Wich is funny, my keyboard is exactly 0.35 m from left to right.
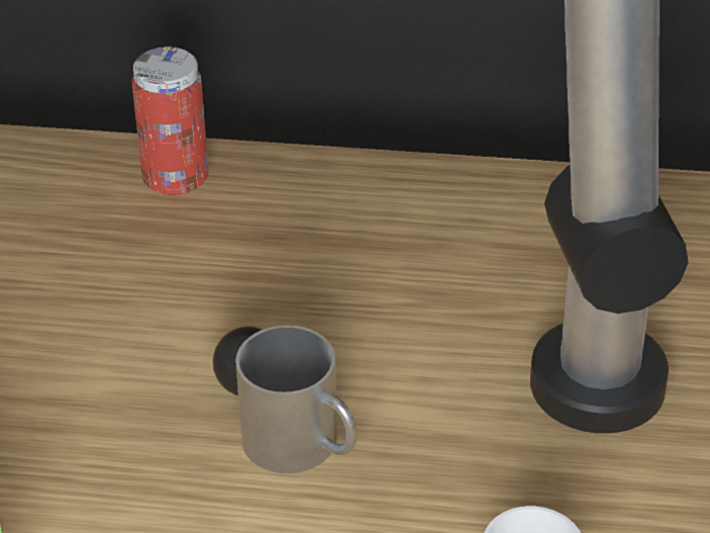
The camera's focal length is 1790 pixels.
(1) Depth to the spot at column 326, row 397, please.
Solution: 1.58 m
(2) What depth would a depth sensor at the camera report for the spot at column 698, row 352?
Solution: 1.74 m
